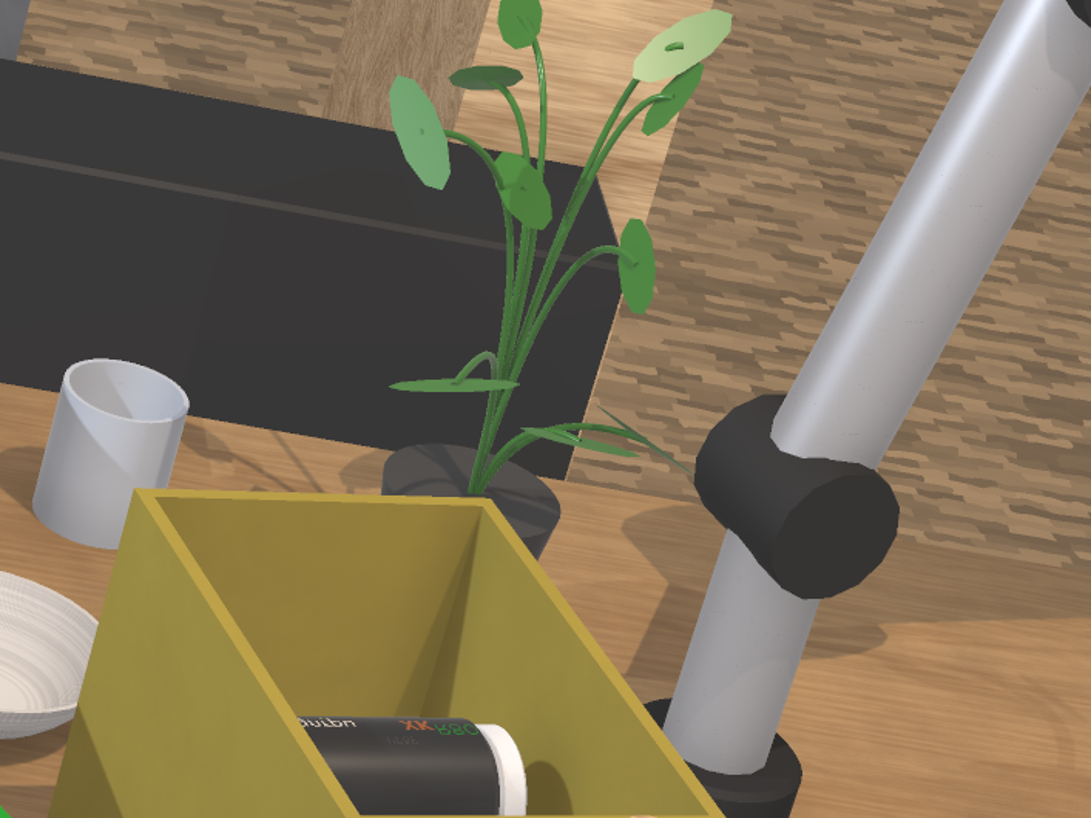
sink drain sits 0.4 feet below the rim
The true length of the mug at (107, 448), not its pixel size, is 0.4 feet.
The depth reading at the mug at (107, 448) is 10.2 feet.
